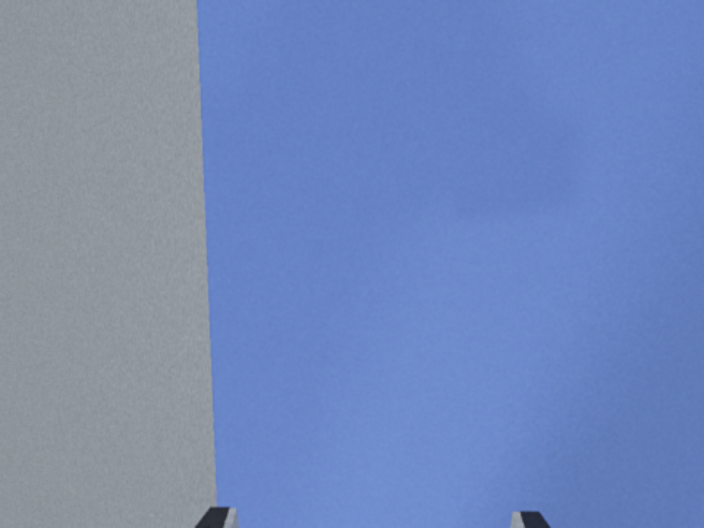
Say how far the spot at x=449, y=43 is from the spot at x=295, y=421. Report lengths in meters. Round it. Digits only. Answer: 0.2
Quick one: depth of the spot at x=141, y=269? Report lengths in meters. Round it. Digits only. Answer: 1.04
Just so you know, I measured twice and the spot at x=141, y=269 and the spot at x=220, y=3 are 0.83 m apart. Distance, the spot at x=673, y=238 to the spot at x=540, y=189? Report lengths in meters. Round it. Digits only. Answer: 0.06
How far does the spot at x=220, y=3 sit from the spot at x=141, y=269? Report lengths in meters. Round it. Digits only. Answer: 0.83
